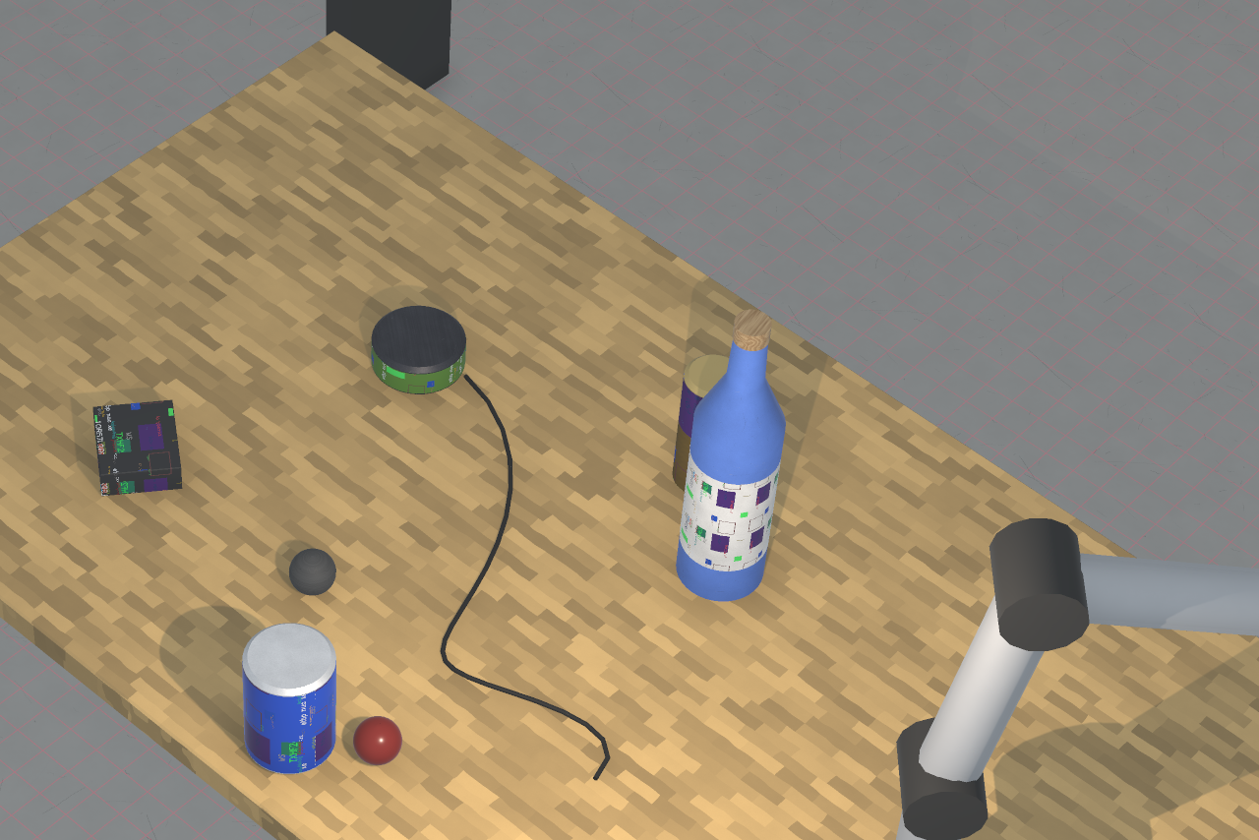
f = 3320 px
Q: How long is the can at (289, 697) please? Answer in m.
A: 0.13
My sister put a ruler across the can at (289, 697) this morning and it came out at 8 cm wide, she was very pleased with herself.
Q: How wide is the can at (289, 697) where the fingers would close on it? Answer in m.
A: 0.08
